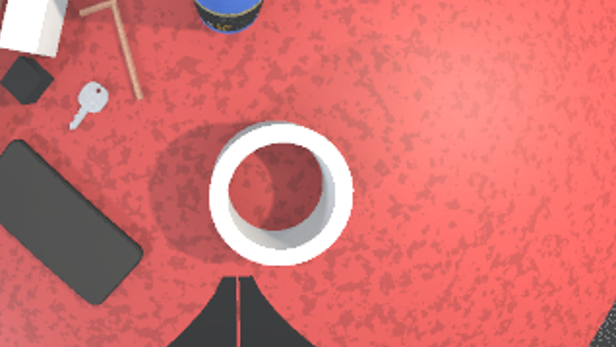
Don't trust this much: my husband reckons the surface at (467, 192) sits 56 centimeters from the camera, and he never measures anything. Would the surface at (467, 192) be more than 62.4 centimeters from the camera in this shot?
no
